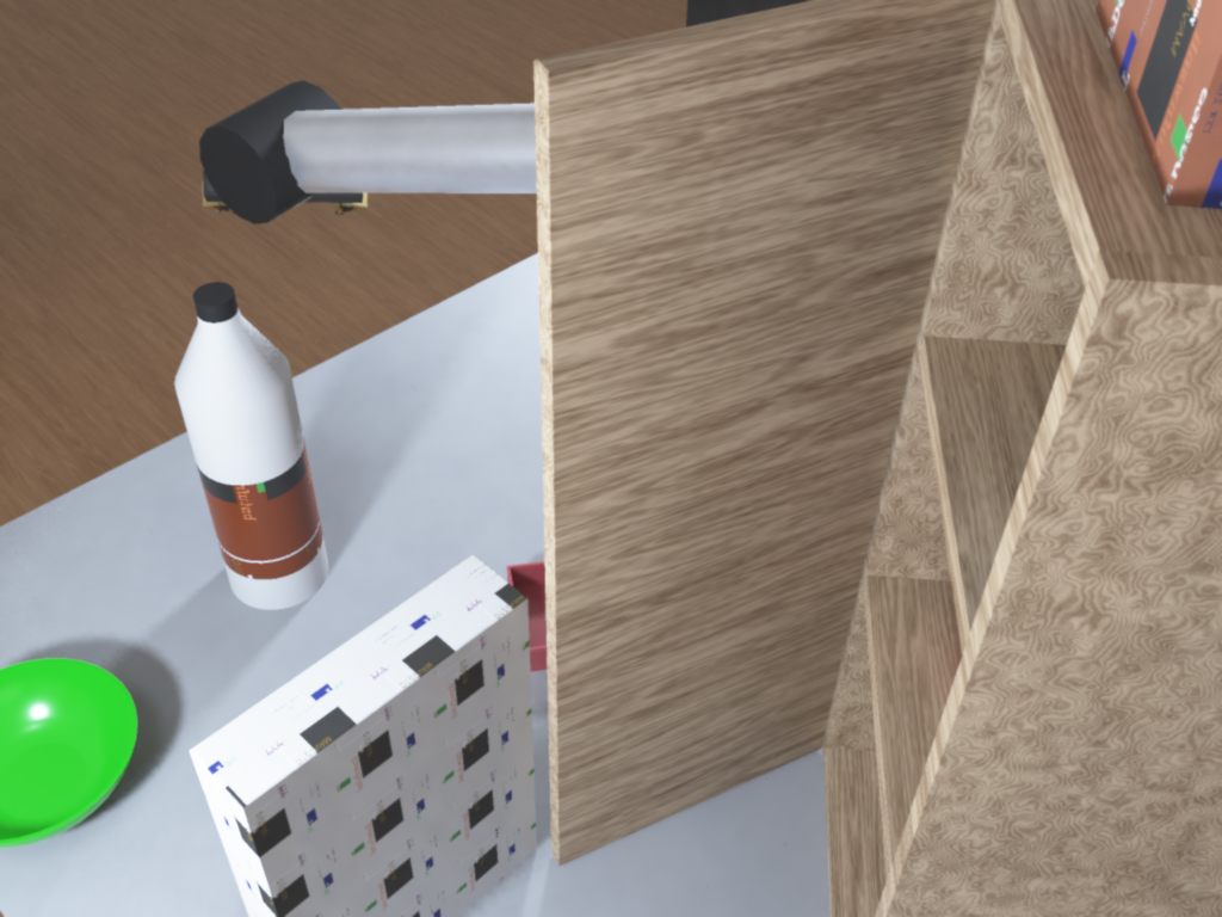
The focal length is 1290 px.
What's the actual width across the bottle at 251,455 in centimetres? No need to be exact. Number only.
8

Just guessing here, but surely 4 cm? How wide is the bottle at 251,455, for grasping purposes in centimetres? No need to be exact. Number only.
8

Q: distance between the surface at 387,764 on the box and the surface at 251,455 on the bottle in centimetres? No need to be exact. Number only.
35

